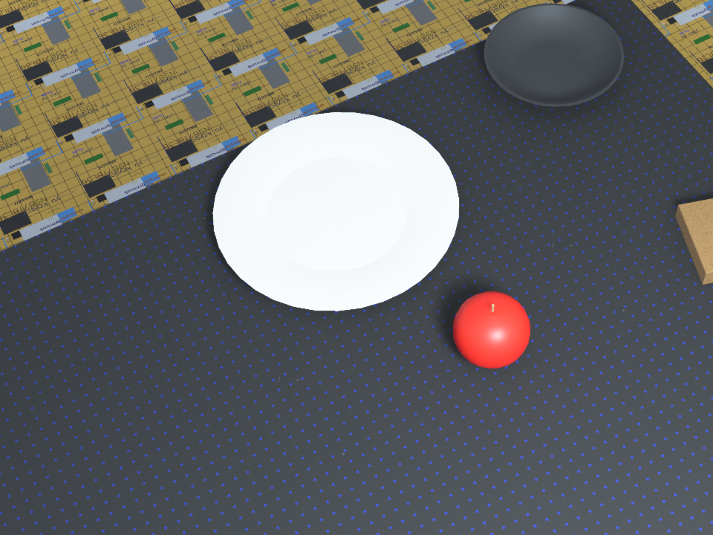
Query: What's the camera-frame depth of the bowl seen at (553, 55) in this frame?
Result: 1.469 meters
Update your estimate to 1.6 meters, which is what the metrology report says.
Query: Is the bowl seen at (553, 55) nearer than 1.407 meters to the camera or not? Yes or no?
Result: no
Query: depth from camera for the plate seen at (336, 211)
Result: 1.486 meters
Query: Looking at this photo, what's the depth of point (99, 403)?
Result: 1.371 meters
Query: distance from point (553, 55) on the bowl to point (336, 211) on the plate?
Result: 0.349 meters
